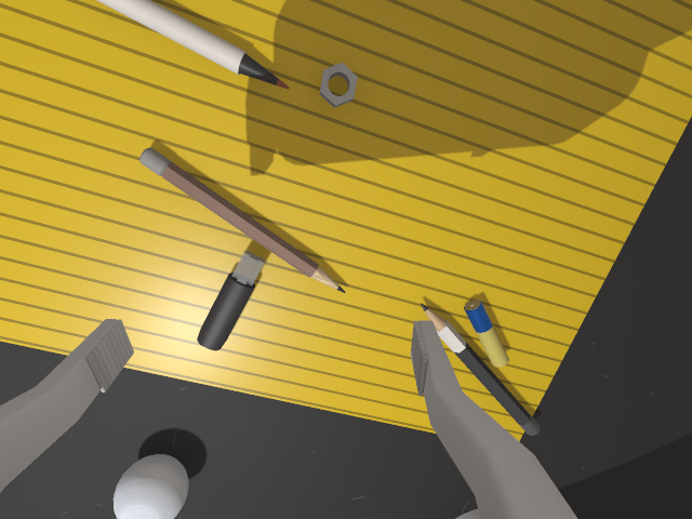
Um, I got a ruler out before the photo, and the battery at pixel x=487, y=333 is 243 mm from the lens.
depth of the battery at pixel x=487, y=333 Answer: 243 mm
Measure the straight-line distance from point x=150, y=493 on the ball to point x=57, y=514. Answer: ~111 mm
